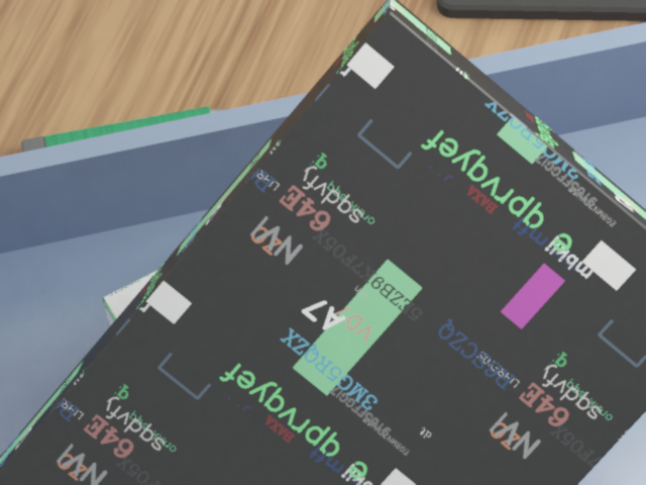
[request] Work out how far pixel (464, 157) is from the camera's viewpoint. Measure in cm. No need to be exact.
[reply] 88
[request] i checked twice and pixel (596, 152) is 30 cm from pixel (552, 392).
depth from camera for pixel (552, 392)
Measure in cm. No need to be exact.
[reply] 94
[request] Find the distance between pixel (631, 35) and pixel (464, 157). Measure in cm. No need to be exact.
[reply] 28
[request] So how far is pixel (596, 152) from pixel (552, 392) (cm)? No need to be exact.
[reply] 30
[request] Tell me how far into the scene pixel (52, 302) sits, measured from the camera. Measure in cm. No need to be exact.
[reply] 117
